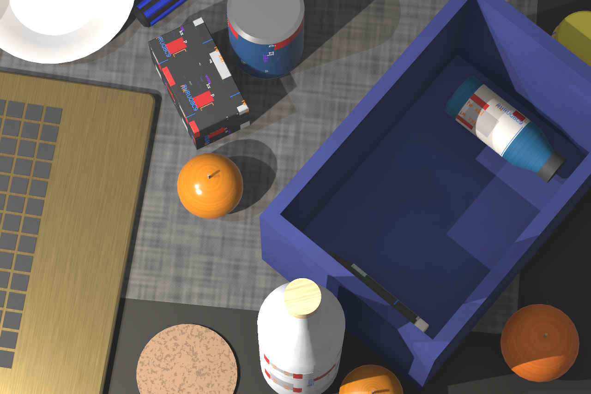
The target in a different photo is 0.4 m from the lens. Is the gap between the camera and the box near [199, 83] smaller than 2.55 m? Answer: yes
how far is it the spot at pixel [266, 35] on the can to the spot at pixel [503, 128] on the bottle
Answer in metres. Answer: roughly 0.25 m
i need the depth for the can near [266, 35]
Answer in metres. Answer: roughly 1.7 m
